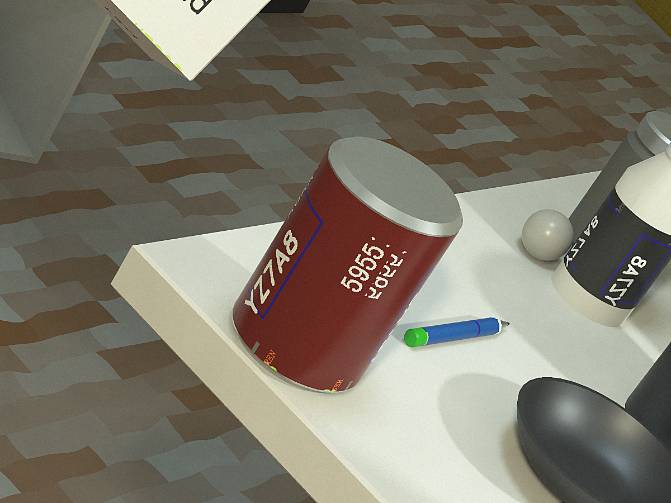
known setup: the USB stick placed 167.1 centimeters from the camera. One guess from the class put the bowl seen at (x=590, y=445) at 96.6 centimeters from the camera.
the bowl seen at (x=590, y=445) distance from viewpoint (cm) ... 94.1
